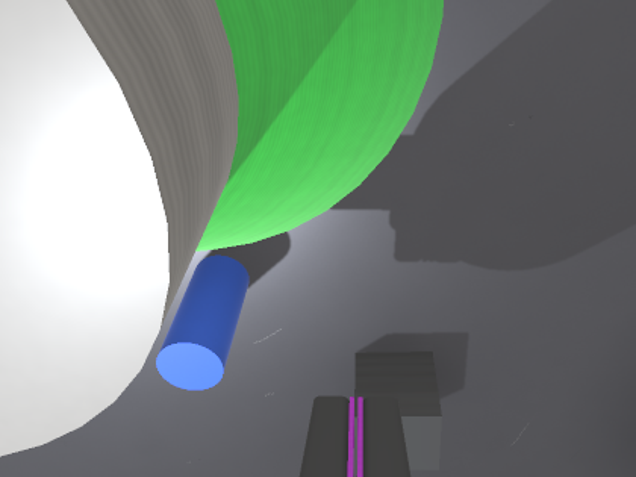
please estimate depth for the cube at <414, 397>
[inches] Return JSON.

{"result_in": 7.1}

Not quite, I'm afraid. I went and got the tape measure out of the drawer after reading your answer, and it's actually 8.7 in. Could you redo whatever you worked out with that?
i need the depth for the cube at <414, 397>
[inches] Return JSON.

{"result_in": 8.7}

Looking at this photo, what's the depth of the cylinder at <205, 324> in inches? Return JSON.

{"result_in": 7.4}

